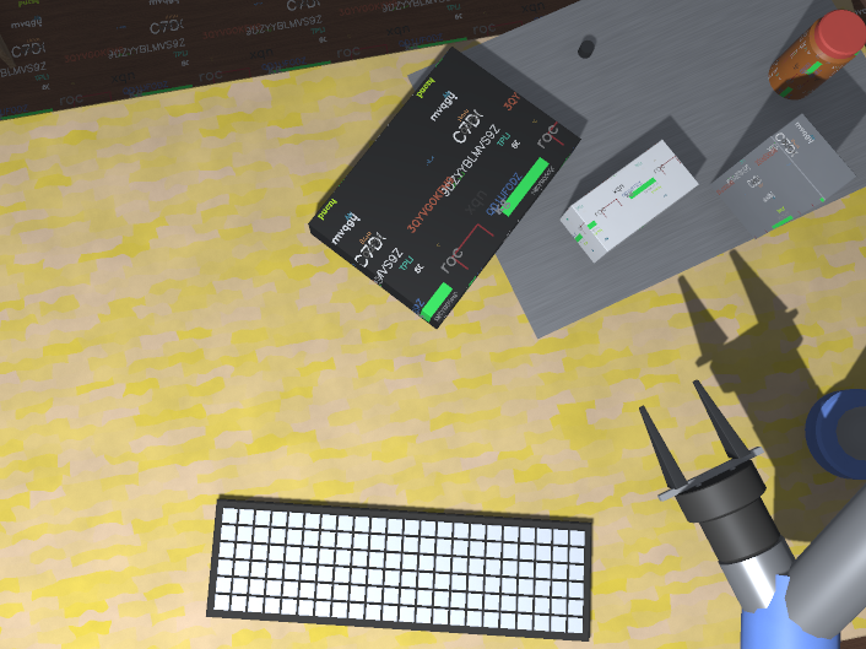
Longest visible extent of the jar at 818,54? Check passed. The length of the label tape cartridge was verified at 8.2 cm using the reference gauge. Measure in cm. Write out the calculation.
Distance ~ 110.8 cm
Edges: (777, 93), (859, 17)
Span in pixels = sqrt((859 - 777)**2 + (93 - 17)**2) = 112 px
Focal length ~ 930 px
Actual span = distance * span in pixels / focal length = 110.8 * 112 / 930 = 13.3 cm
